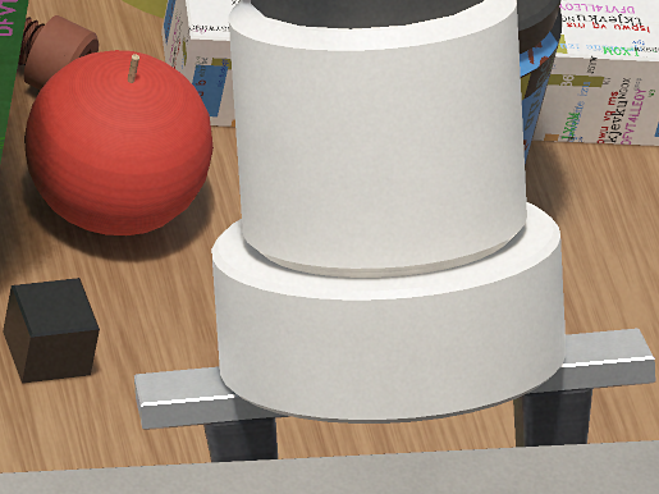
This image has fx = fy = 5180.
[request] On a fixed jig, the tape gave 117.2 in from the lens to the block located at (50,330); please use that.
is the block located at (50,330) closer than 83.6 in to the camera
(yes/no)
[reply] No.
